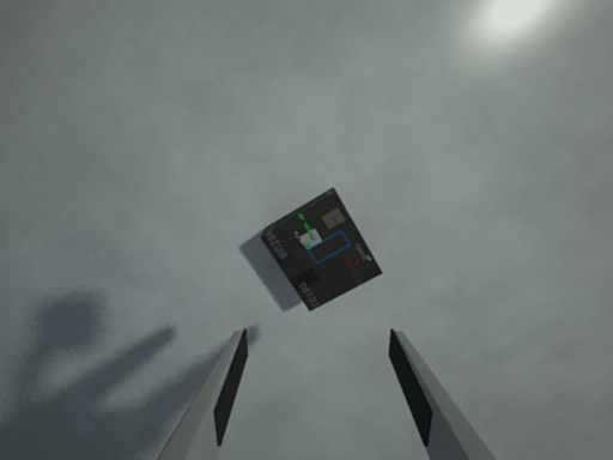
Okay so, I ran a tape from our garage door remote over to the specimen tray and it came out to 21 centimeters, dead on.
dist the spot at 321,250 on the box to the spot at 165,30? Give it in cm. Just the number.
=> 17
